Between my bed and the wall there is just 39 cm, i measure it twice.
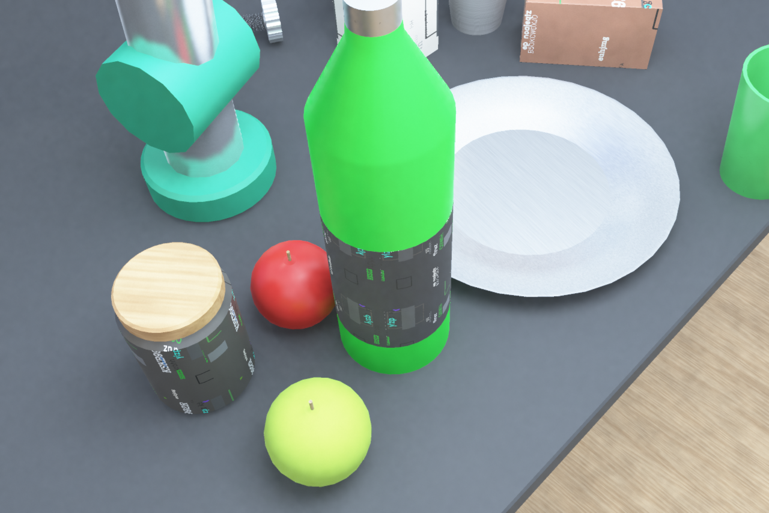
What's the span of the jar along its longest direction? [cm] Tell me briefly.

13.2 cm, roughly.

